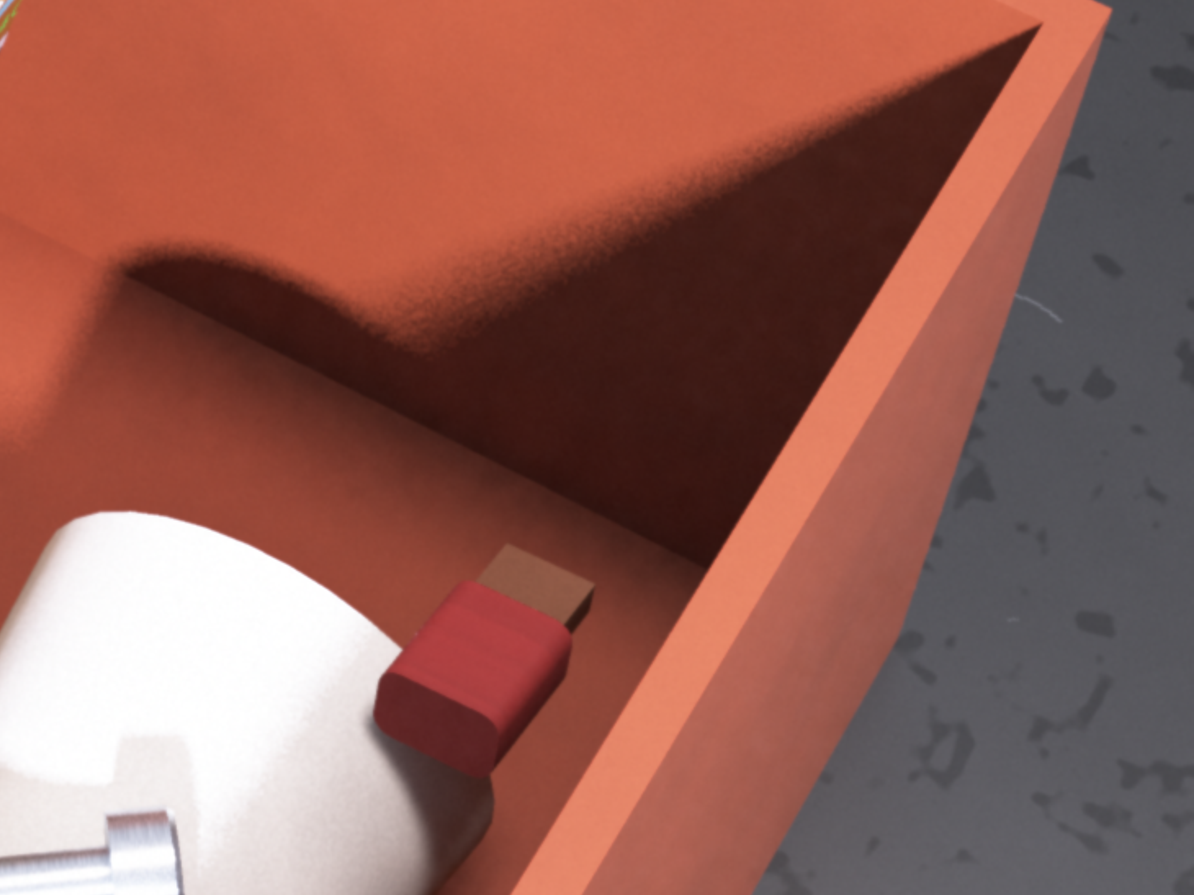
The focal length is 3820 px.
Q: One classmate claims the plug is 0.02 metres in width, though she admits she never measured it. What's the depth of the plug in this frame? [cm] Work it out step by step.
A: True size ≈ 2.1 cm
Edge pixels: (432, 614), (545, 702)
Apparent size = √((545 - 432)² + (702 - 614)²) = 143 px
Depth = focal length × true size / apparent size = 3820 × 2.1 / 143 = 56.1 cm
